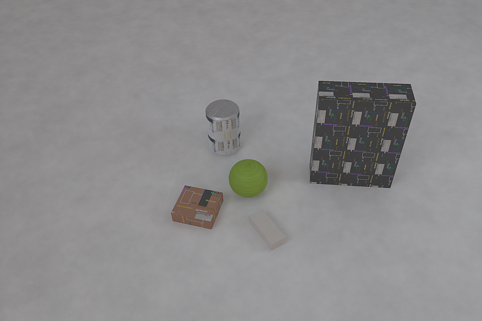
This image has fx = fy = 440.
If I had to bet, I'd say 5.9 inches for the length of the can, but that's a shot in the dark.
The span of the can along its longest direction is 4.9 inches.
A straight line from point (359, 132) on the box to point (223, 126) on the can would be 11.3 inches long.
